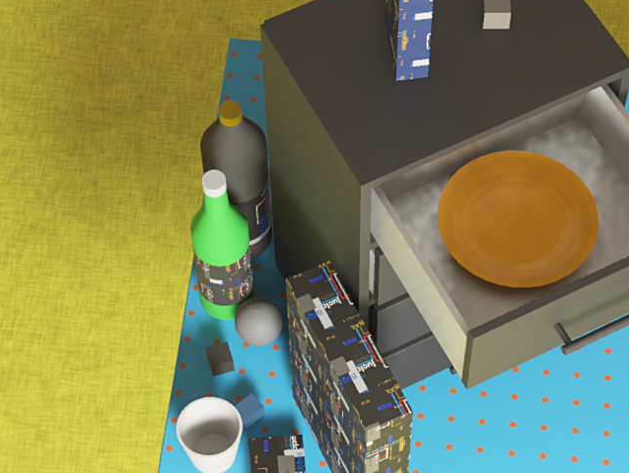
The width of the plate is 0.18 metres.
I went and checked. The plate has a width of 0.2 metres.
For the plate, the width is 0.2 metres.
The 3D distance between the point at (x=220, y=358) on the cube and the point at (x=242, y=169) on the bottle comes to 0.3 metres.
